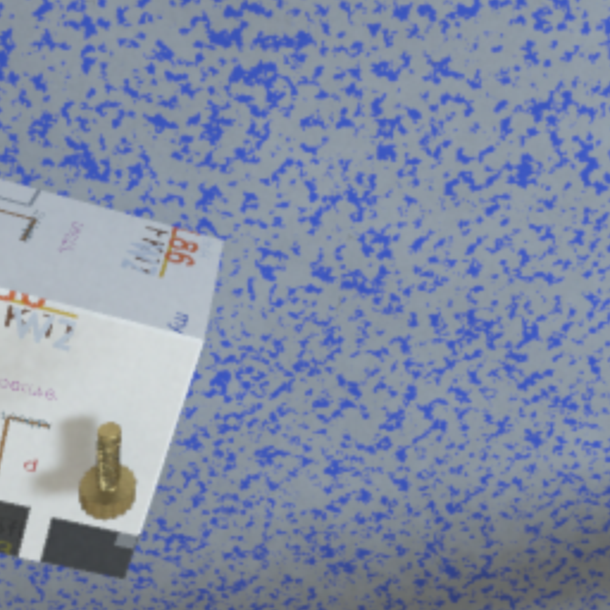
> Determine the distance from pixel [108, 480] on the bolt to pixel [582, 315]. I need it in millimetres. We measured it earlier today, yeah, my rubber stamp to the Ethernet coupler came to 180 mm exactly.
148 mm
